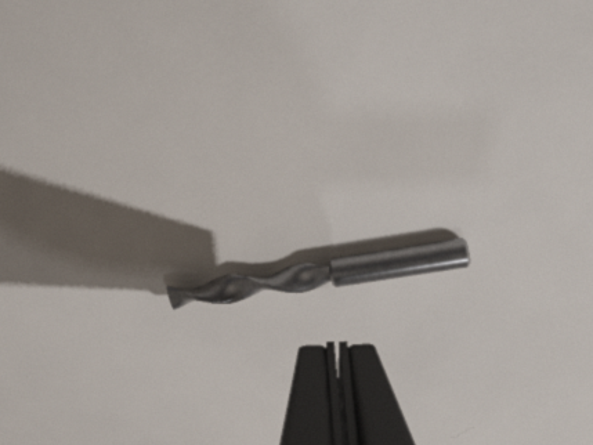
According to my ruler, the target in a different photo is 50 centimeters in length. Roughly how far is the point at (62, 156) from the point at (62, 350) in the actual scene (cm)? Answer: 5.8 centimeters
